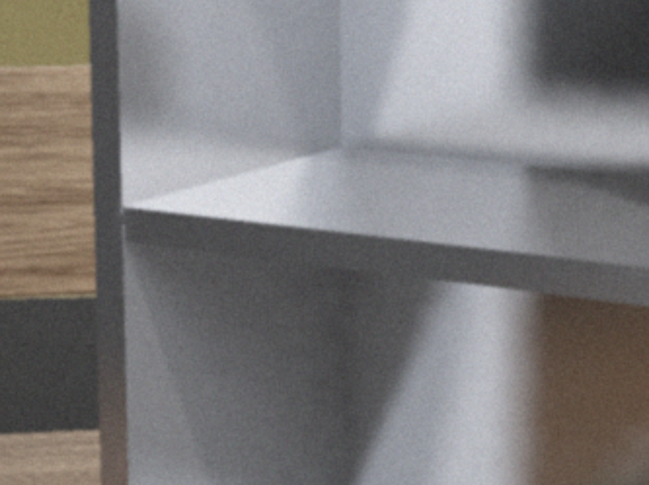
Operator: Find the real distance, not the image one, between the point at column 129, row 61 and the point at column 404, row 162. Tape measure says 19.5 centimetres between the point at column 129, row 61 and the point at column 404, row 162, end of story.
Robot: 19.5 centimetres
